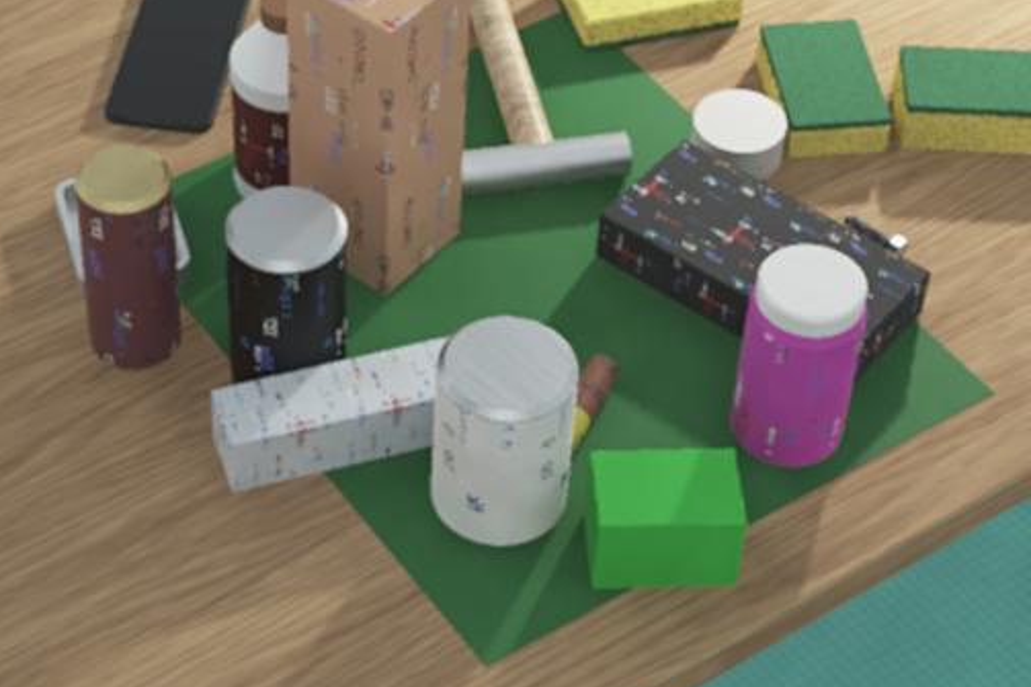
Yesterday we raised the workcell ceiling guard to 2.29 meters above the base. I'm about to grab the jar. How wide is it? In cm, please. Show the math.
Depth ≈ 142.5 cm
Opposite edges: (743, 344), (853, 366)
Size in the image = √((853 − 743)² + (366 − 344)²) = 112 px
Focal length ≈ 2650 px
Real size = depth × size in the image ÷ focal length = 142.5 × 112 ÷ 2650 = 6.0 cm
